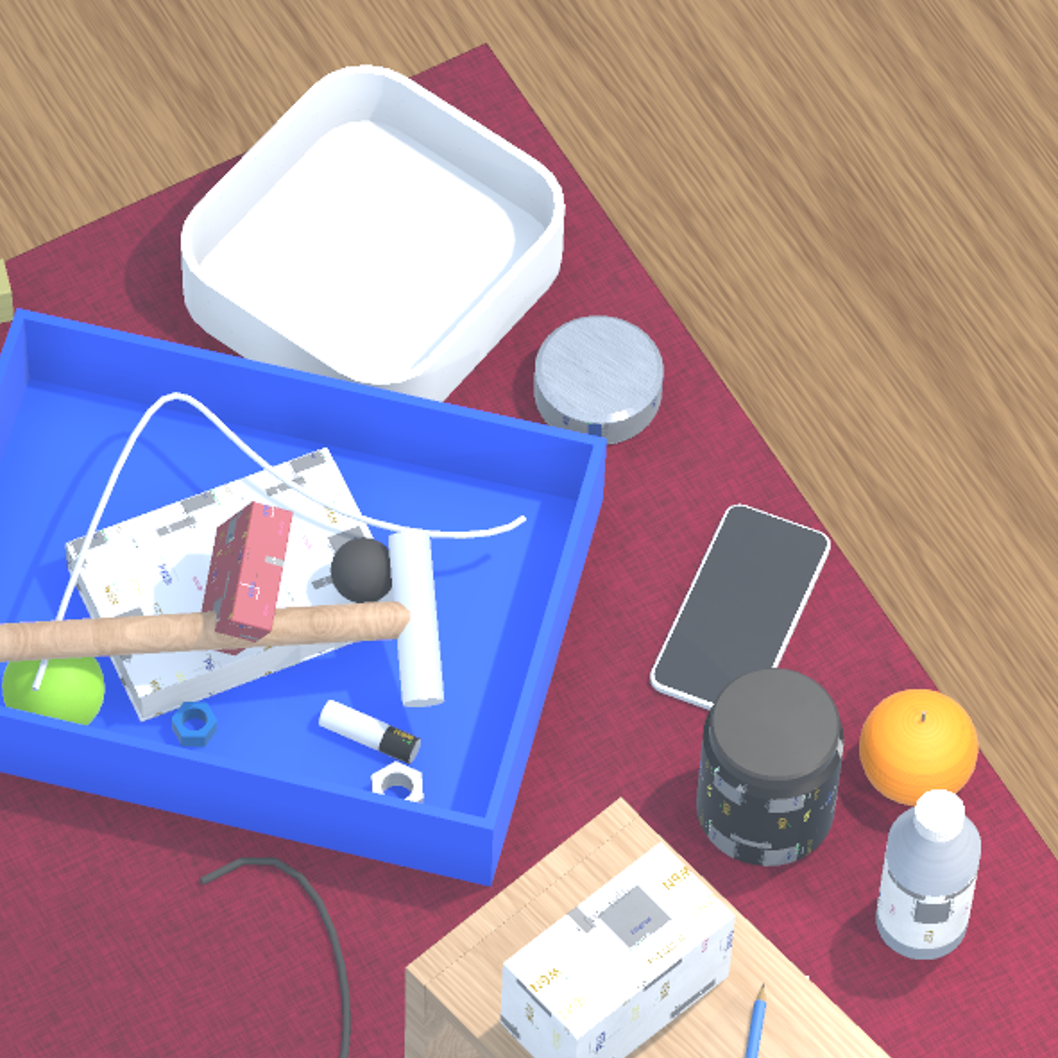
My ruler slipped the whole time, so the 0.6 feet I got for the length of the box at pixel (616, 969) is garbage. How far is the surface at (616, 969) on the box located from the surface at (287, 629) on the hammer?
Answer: My estimate is 1.6 feet.
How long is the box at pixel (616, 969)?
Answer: close to 0.5 feet
